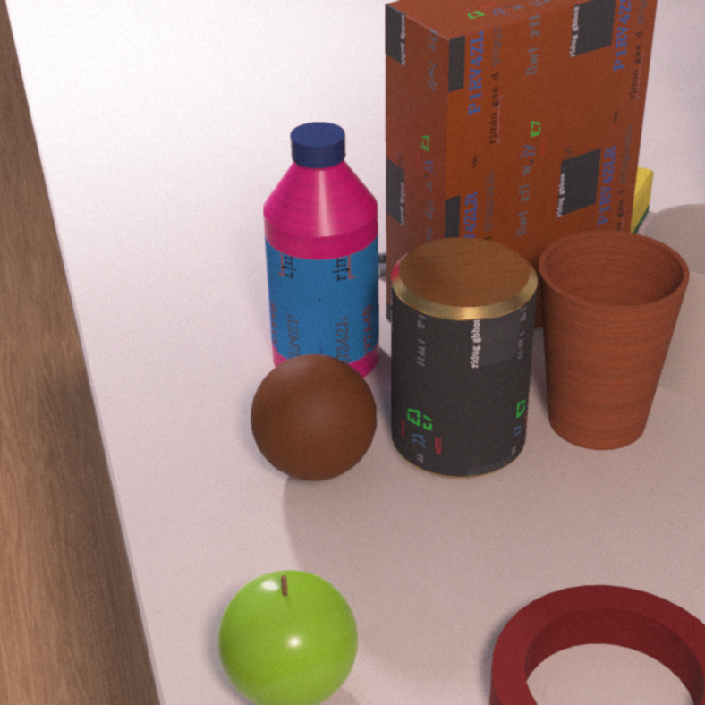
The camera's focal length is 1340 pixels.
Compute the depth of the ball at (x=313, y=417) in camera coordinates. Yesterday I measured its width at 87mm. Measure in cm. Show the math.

Real span = 8.7 cm (given)
Edge pixels: (250, 417), (376, 417)
Apparent span = 376 - 250 = 126 px
Distance from the camera = focal length × real span / apparent span = 1340 × 8.7 / 126 = 92.5 cm
